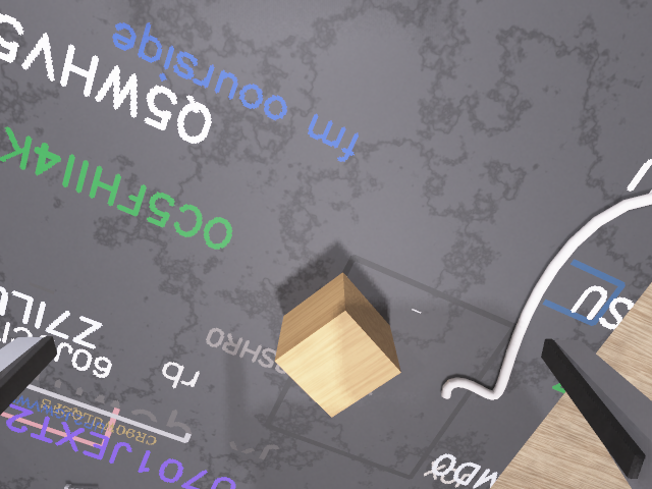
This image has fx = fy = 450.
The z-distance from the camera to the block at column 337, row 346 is 22 centimetres.
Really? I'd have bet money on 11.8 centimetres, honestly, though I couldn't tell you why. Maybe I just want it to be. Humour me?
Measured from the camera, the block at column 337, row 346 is 22 centimetres away.
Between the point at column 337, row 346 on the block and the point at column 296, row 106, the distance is 12.2 centimetres.
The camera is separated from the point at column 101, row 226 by 24.8 centimetres.
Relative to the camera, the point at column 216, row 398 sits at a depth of 28.8 centimetres.
